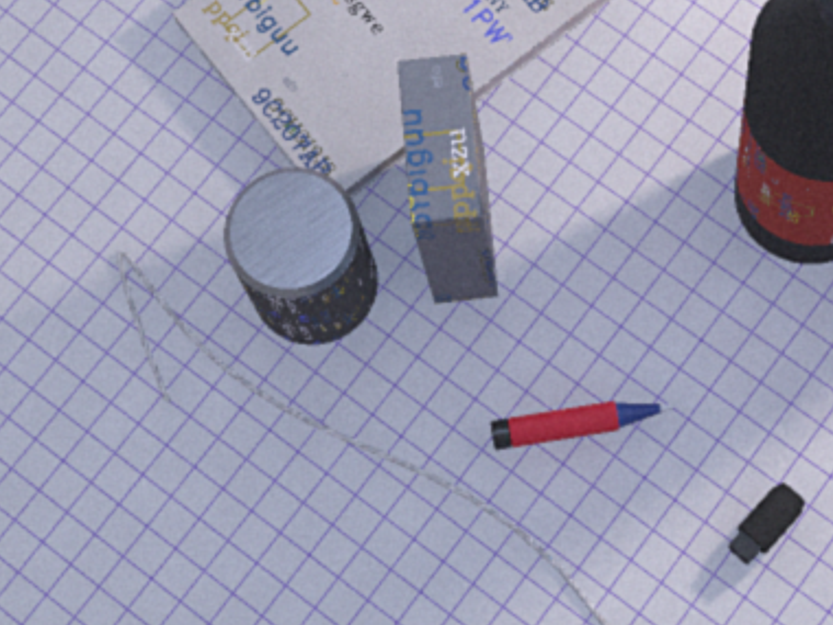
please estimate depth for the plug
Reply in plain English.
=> Around 1.37 meters.
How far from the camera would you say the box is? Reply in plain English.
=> Depth: 1.3 meters.
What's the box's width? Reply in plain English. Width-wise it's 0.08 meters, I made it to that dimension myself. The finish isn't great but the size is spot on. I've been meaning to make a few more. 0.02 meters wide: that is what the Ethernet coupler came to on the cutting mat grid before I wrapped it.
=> It's 0.08 meters.
